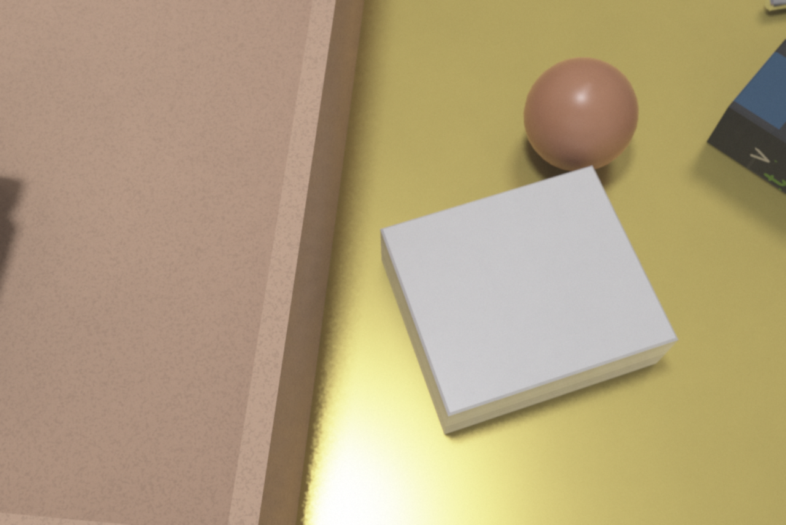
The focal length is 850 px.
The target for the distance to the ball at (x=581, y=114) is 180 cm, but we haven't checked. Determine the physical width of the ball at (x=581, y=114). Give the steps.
Depth ≈ 31.4 cm
Endpoints: (524, 119), (638, 107)
Size in pixels = √((638 − 524)² + (119 − 107)²) = 115 px
True size = depth × size in pixels / focal length = 31.4 × 115 / 850 = 4.2 cm
